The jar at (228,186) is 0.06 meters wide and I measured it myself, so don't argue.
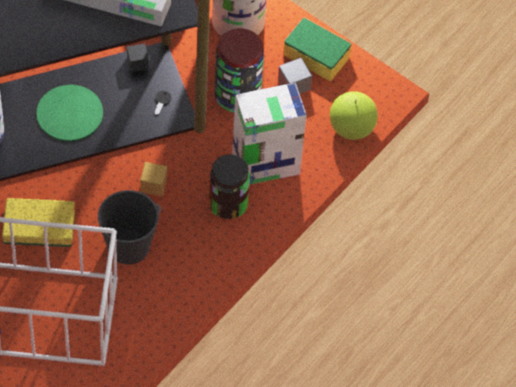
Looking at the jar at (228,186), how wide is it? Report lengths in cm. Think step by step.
Physical size ≈ 6.0 cm (as stated)
Answer: 6.0 cm
